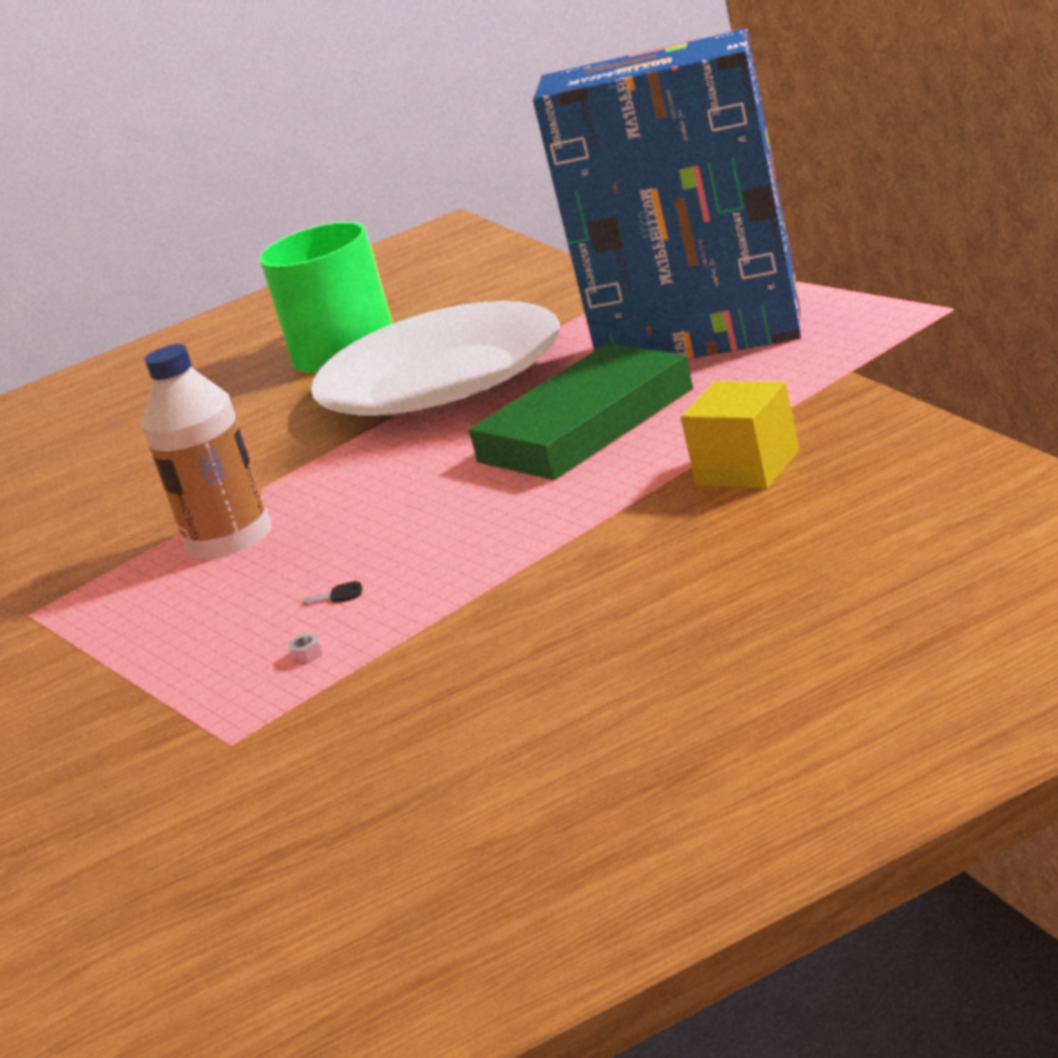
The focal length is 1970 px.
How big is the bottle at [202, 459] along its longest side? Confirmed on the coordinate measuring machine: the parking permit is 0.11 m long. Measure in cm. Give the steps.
Depth ≈ 136.4 cm
Edges: (163, 347), (233, 553)
Apparent size = √((233 - 163)² + (553 - 347)²) = 218 px
Actual size = depth · apparent size / focal length = 136.4 · 218 / 1970 = 15.1 cm
